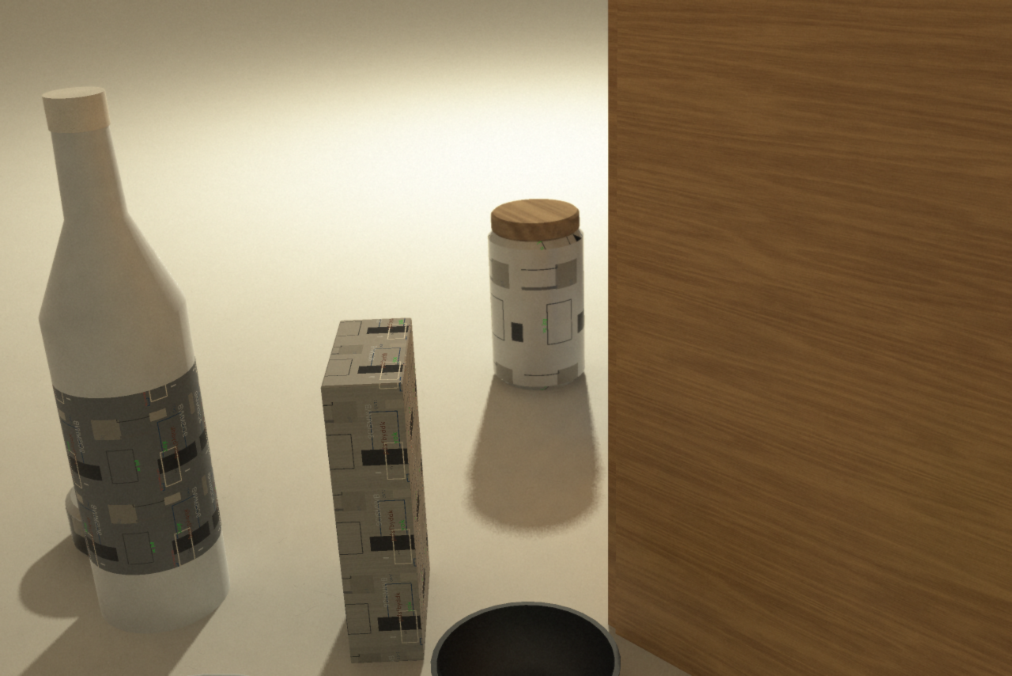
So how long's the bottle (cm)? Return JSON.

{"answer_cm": 30.5}

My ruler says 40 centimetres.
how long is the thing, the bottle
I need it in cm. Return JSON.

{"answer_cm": 40}

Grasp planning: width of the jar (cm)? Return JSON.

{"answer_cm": 9.8}

